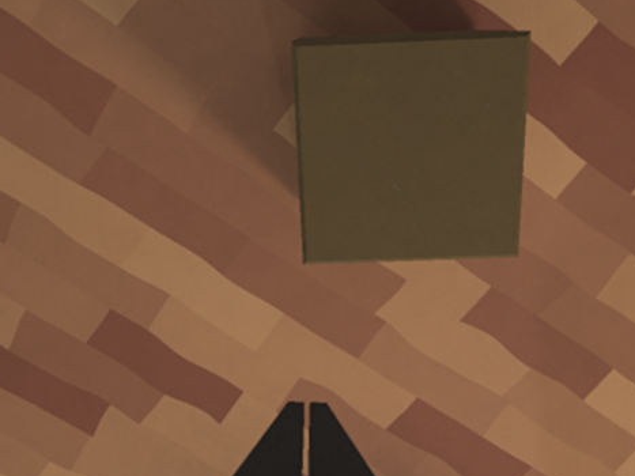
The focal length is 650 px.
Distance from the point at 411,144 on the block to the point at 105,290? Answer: 13.2 cm
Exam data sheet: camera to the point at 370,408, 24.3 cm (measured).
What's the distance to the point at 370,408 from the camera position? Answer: 24.3 cm
